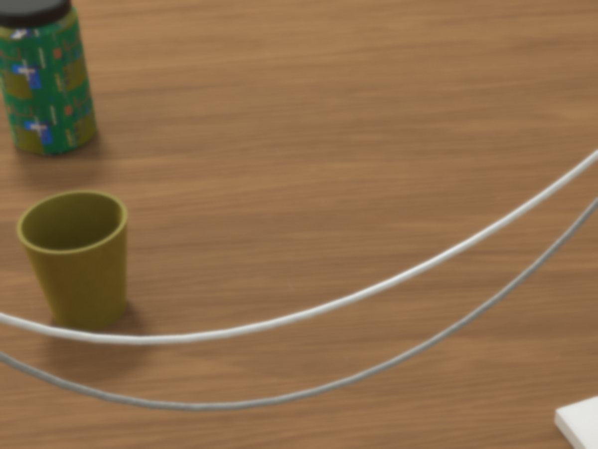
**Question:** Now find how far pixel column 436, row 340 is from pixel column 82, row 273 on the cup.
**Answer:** 29.5 cm

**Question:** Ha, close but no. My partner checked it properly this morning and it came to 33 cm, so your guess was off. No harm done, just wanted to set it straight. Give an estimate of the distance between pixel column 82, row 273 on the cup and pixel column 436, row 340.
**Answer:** 33 cm

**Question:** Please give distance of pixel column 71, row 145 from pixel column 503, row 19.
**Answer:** 53.6 cm

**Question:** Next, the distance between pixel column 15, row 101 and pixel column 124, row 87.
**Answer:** 17 cm

